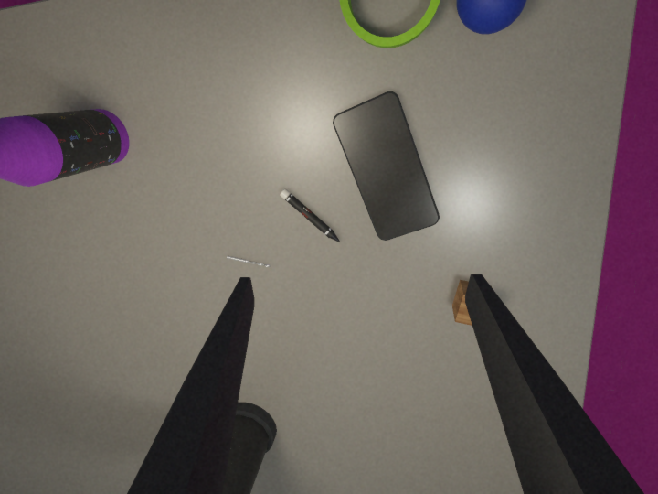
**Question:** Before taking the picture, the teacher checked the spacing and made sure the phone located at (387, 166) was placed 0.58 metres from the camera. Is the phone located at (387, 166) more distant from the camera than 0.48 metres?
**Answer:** yes

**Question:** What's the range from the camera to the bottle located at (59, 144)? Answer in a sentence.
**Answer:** The depth is 0.52 metres.

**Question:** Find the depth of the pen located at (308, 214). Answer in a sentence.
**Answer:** It's 0.63 metres away.

